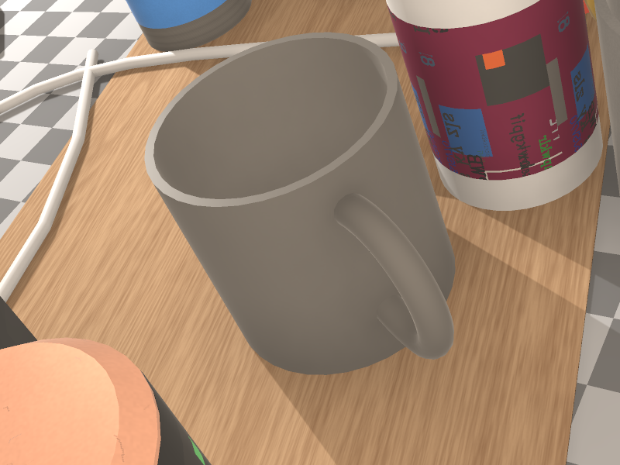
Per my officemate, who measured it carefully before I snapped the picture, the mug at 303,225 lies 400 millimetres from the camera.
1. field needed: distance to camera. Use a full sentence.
The mug at 303,225 has a depth from the camera of 400 millimetres.
